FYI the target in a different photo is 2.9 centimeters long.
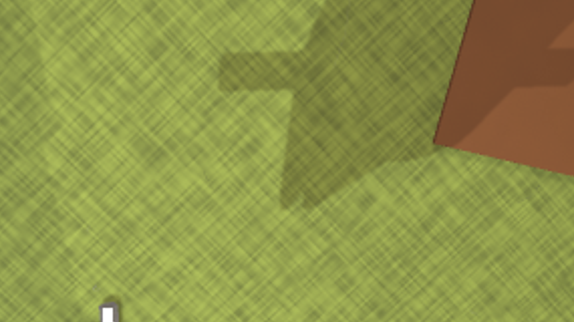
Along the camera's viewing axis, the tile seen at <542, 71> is 25.5 centimeters out.
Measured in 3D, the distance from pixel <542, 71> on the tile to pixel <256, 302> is 16.4 centimeters.
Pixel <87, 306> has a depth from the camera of 22.8 centimeters.
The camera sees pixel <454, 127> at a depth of 25 centimeters.
